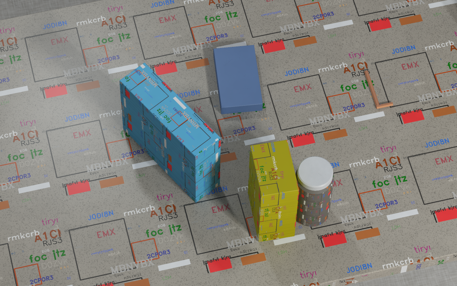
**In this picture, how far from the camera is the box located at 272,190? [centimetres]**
286 centimetres

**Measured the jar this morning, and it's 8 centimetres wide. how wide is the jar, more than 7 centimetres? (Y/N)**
Y

